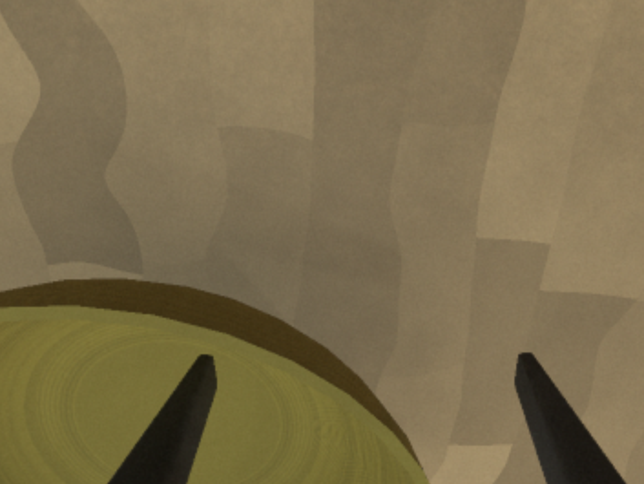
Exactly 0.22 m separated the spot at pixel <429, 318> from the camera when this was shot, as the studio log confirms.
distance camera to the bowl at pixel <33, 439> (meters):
0.243
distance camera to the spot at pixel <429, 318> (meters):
0.22
